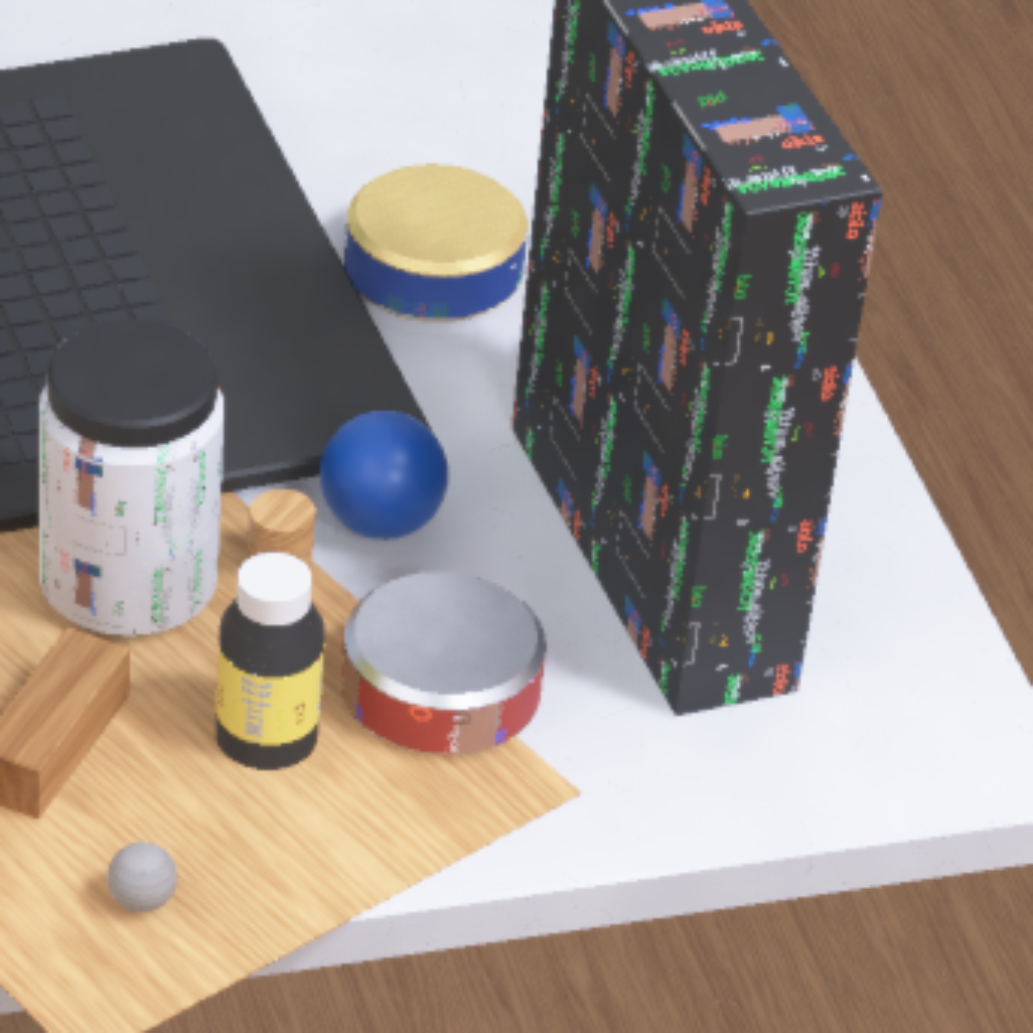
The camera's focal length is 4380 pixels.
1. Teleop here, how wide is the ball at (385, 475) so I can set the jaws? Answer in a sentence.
The span of the ball at (385, 475) from edge to edge is 6 cm.
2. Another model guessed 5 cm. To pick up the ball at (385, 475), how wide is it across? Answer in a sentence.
The ball at (385, 475) has a width of 6 cm.
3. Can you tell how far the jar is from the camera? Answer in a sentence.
Measured from the camera, the jar is 182 cm away.
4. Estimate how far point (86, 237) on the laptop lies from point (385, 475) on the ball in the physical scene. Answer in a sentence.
Point (385, 475) on the ball and point (86, 237) on the laptop are 25 cm apart.
